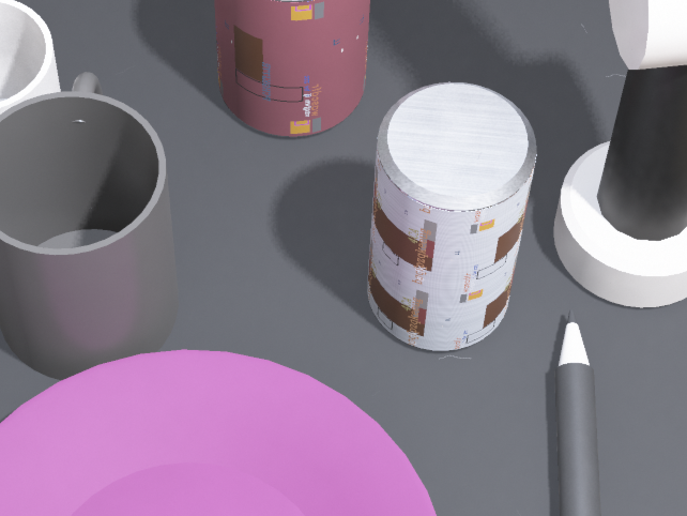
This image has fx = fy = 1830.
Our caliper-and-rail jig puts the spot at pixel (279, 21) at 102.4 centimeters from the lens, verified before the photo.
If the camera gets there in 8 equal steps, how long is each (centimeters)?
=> 12.8 centimeters.
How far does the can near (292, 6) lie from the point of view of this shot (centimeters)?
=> About 101.3 centimeters.
